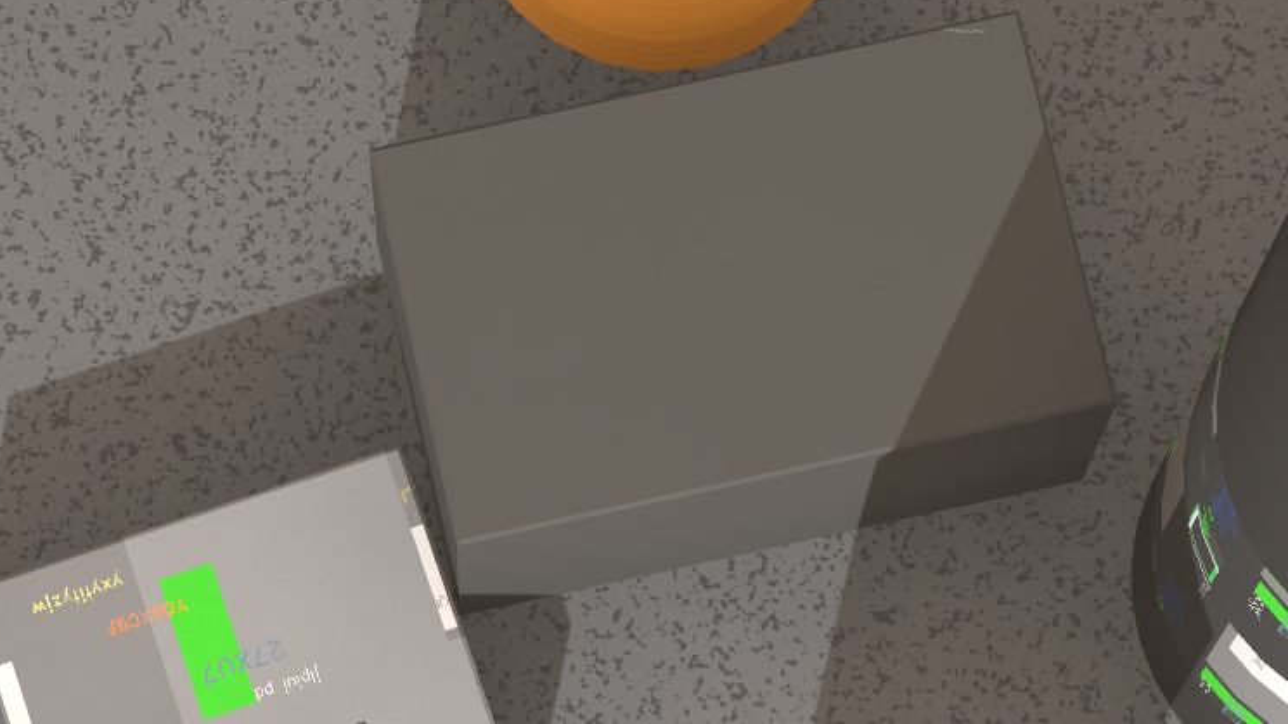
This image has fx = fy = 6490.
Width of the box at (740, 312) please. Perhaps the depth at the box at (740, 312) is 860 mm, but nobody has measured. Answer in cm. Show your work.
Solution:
Distance ≈ 116.6 cm
Edges: (409, 383), (1074, 238)
Size in the image = √((1074 − 409)² + (383 − 238)²) = 681 px
Physical size = distance × size in the image ÷ focal length = 116.6 × 681 ÷ 6490 = 12.2 cm
